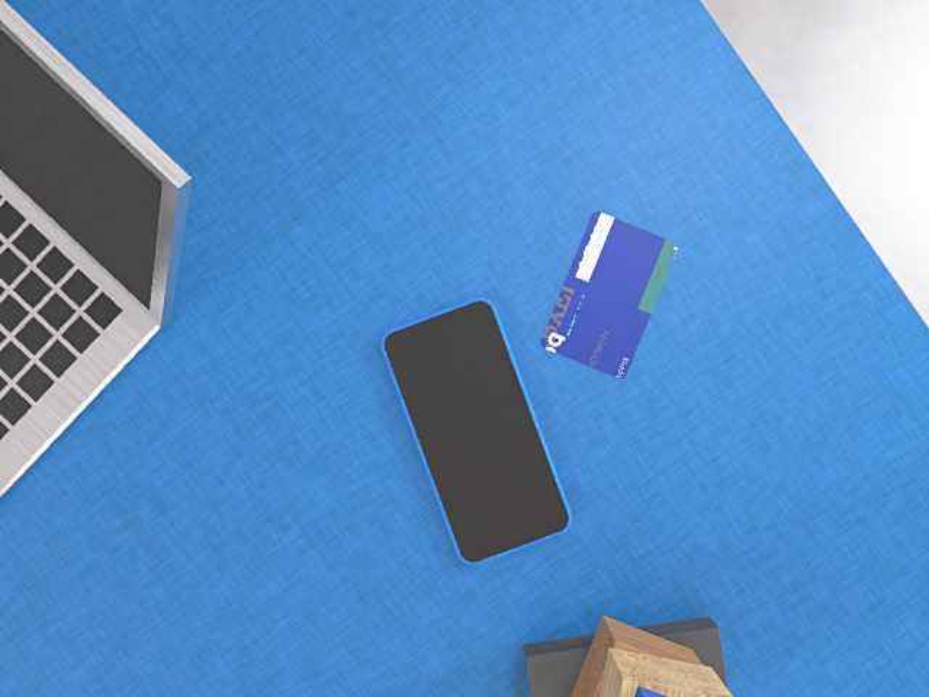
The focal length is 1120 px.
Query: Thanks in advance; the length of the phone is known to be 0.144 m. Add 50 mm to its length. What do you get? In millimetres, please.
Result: That comes to 194 mm.
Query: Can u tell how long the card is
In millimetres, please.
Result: 85 mm end to end.
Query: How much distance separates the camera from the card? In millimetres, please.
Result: The camera is 657 mm from the card.
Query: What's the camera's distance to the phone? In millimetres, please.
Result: Depth: 651 mm.
